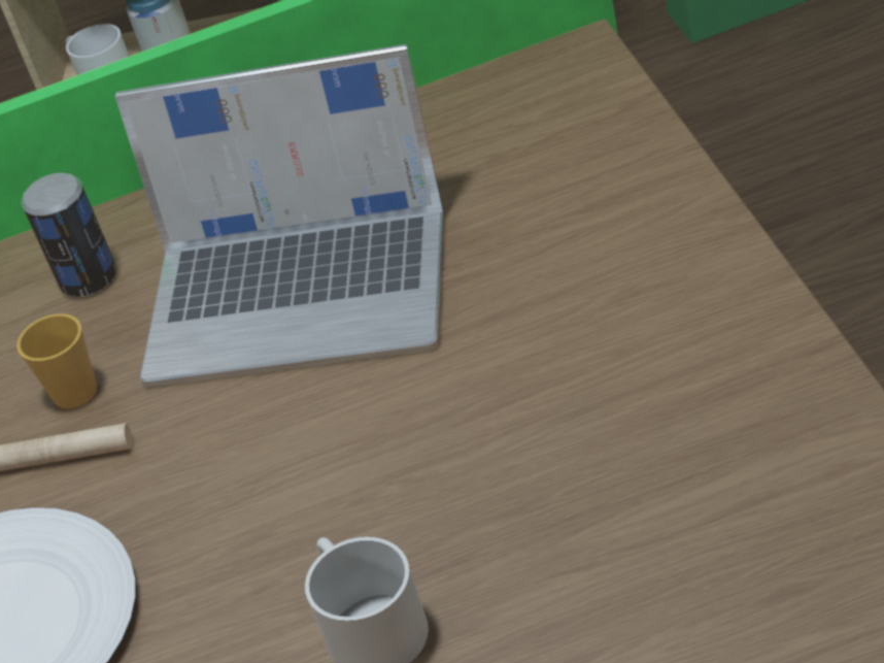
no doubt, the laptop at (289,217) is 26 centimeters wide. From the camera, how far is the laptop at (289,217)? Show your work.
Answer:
Physical size ≈ 26.0 cm (given)
Opposite edges: (158, 231), (439, 195)
Apparent size = sqrt((439 - 158)^2 + (231 - 195)^2) = 283 px
Focal length ≈ 1900 px
Depth = focal length * physical size / apparent size = 1900 * 26.0 / 283 = 174.6 cm
